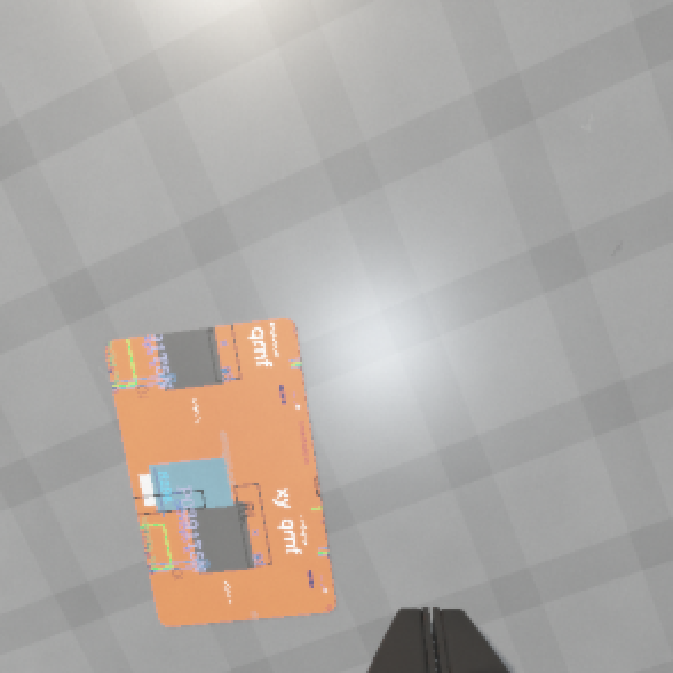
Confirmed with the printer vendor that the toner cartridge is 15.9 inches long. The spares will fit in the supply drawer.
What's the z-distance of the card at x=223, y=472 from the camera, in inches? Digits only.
6.1
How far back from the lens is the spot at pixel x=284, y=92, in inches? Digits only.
6
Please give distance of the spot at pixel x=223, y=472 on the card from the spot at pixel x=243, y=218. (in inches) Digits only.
2.8
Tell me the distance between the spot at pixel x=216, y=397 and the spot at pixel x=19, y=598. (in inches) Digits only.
3.5
